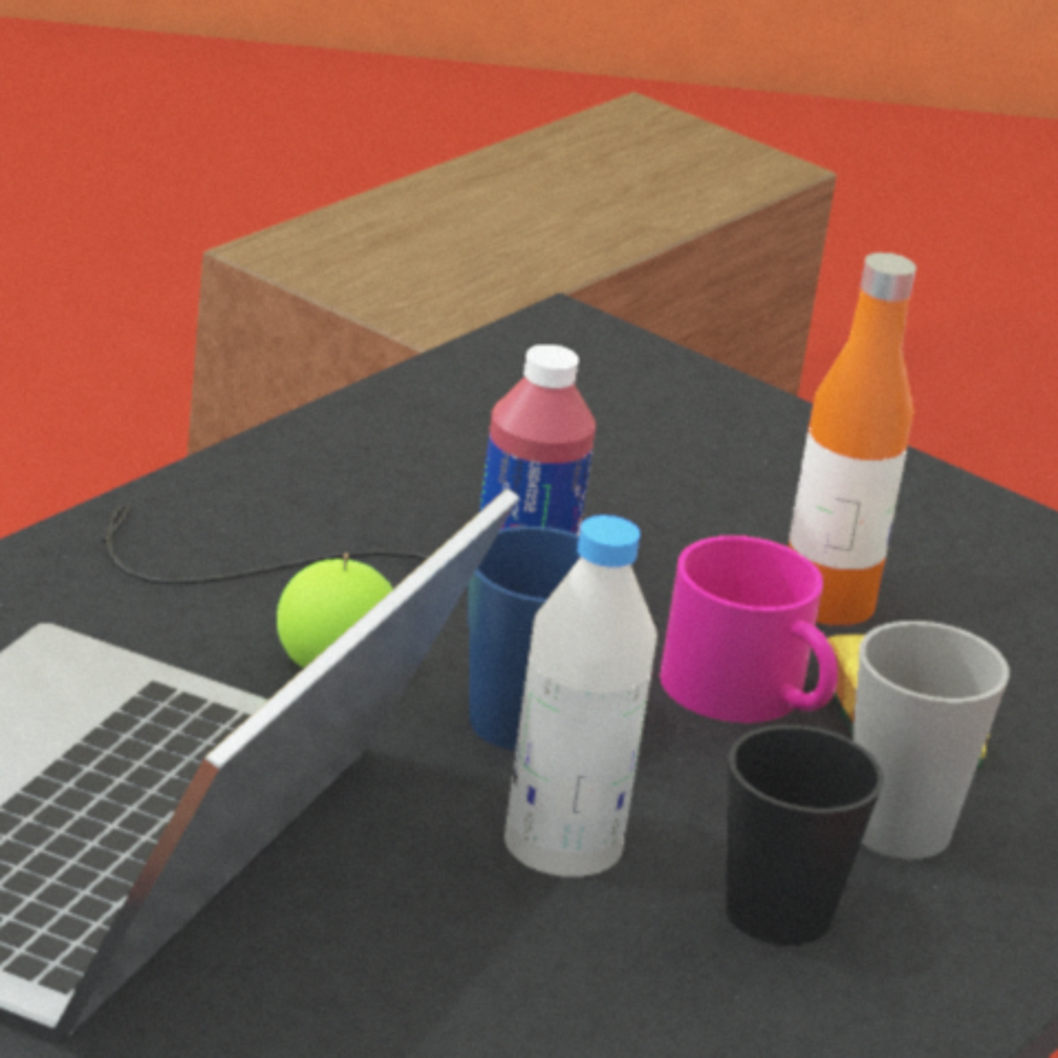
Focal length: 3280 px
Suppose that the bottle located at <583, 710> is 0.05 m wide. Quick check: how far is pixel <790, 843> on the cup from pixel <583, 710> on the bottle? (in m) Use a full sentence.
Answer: Measured point to point, pixel <790, 843> on the cup and pixel <583, 710> on the bottle are 0.1 m apart.
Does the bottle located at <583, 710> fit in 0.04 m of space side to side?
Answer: No.
